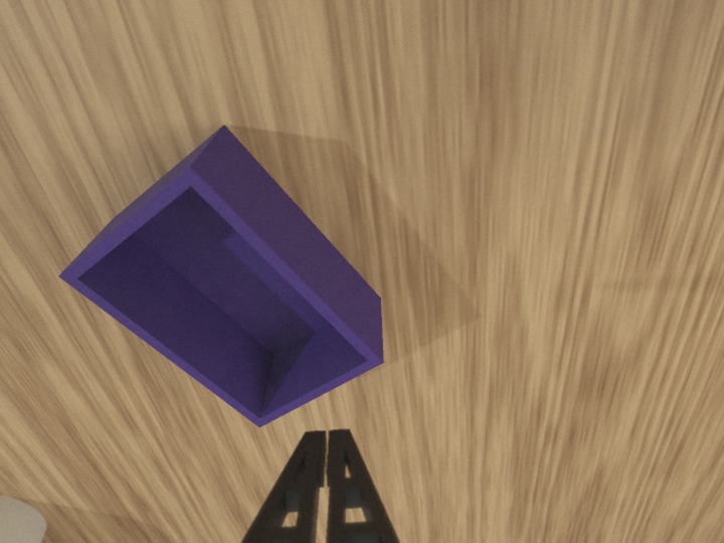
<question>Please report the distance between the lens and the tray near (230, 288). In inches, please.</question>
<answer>8.3</answer>
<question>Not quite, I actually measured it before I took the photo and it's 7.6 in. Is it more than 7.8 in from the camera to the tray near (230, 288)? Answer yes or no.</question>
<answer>no</answer>
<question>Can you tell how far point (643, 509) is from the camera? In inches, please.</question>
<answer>11.3</answer>
